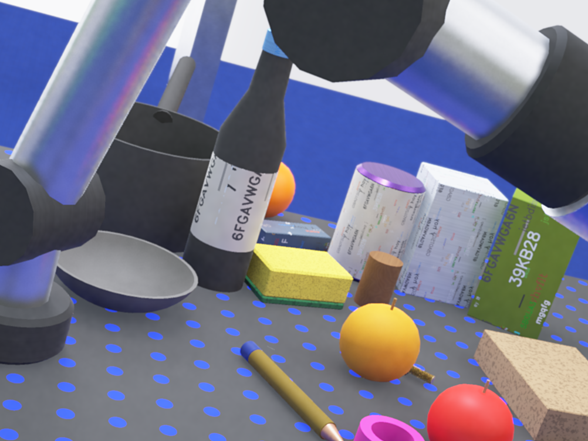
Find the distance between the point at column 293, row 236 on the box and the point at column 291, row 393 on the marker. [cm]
My estimate is 33.3cm.
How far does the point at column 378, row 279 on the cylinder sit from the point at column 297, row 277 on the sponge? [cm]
About 9.1cm.
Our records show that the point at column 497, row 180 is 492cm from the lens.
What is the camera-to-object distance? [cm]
The stated value is 492cm.
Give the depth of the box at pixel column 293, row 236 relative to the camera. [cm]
Depth: 110.9cm.
